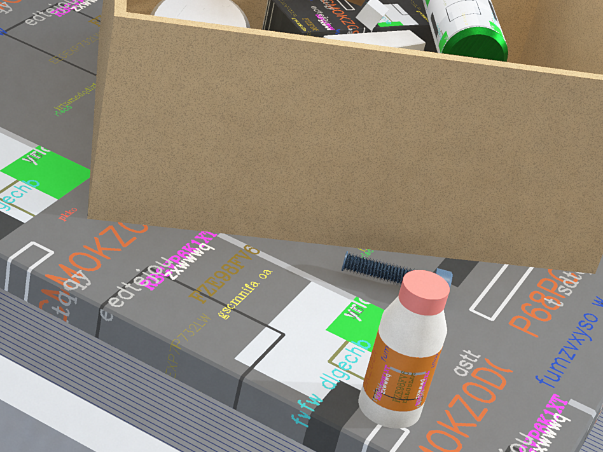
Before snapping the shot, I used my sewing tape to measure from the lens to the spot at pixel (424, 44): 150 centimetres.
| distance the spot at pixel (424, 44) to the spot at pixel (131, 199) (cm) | 36.6 |
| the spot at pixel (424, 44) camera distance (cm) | 150 |
